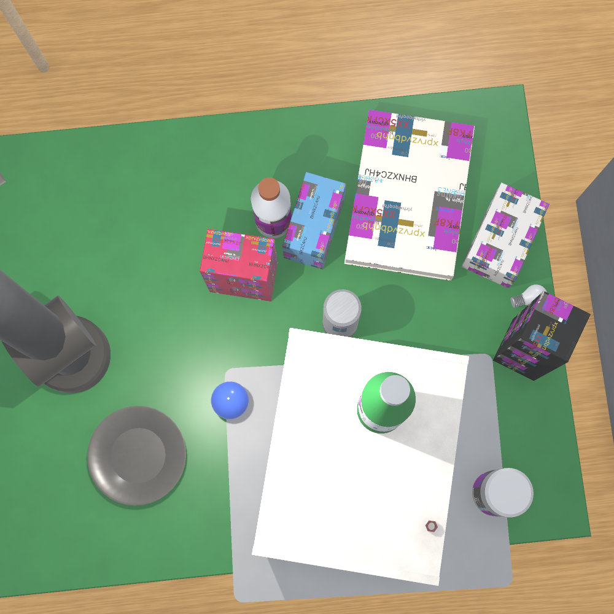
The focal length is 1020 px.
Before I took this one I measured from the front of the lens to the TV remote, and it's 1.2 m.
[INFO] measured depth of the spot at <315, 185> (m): 1.52
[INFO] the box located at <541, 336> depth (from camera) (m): 1.33
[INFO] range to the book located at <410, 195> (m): 1.56
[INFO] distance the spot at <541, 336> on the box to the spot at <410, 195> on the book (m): 0.34
